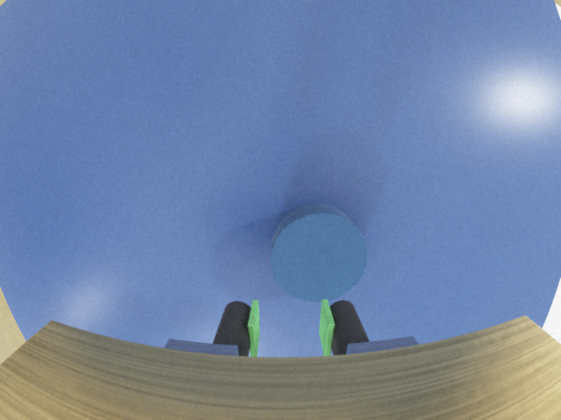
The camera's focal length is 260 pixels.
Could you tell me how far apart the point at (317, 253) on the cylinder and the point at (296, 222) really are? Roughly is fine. 0.02 m
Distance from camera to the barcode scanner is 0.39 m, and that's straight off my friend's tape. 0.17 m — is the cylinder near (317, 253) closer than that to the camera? yes
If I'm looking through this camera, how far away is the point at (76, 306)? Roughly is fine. 0.17 m
